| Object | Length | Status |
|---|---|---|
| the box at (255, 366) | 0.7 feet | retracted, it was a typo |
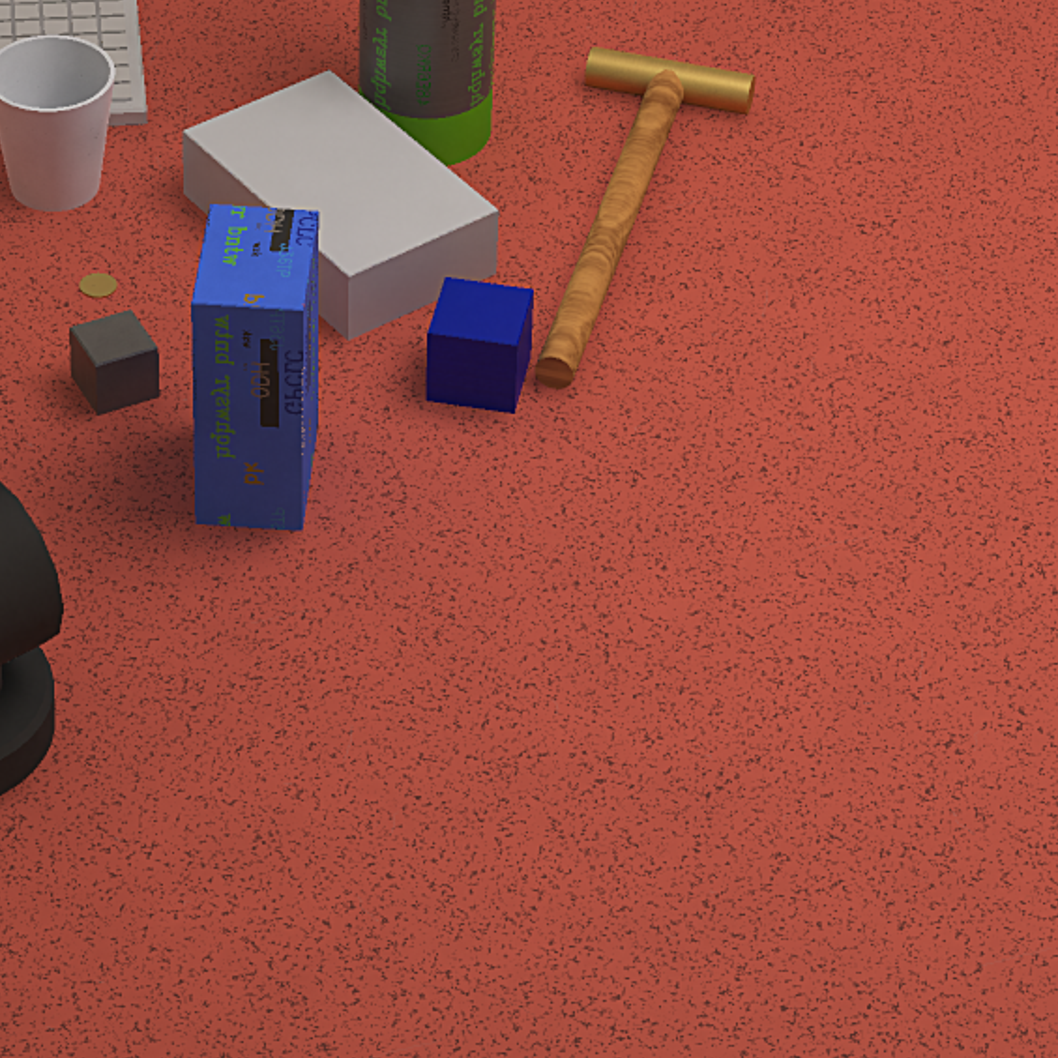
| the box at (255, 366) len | 0.6 feet |
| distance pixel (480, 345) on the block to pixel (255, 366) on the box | 0.6 feet |
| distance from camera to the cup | 9 feet |
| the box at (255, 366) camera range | 8.2 feet |
